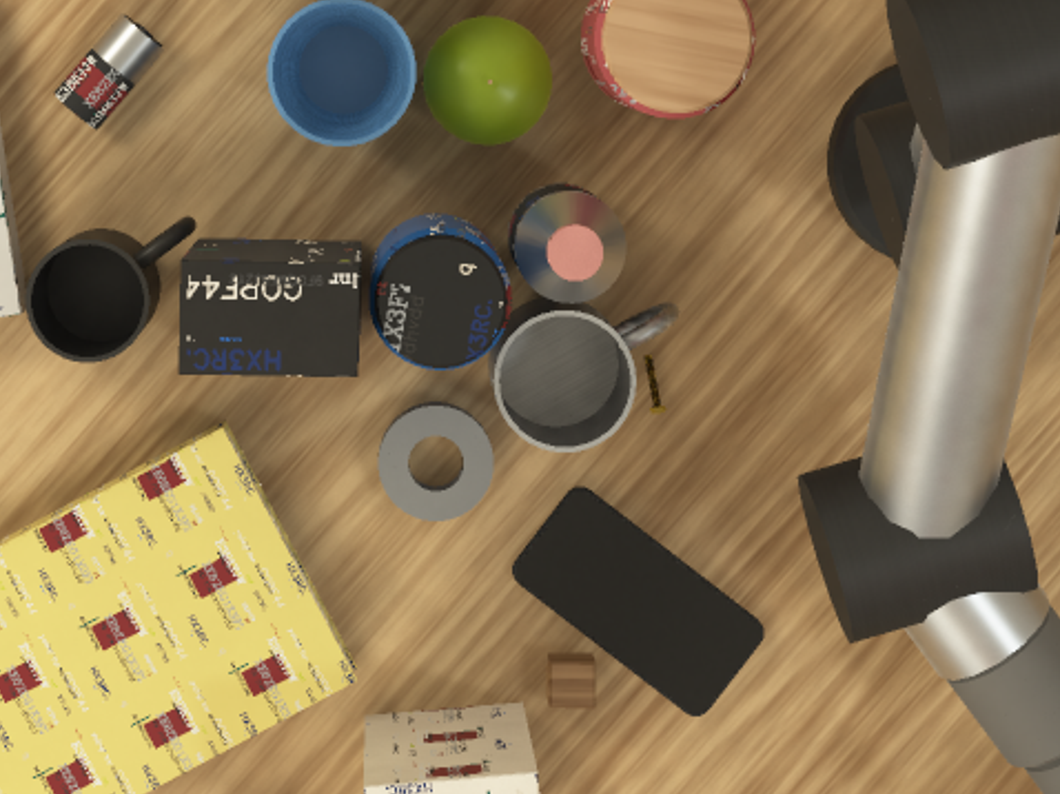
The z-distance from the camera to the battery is 176 centimeters.
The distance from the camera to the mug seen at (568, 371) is 179 centimeters.
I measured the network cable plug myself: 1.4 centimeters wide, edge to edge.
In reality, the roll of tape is 7 centimeters wide.
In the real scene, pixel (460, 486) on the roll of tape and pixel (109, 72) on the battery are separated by 31 centimeters, point to point.
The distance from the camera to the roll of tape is 177 centimeters.
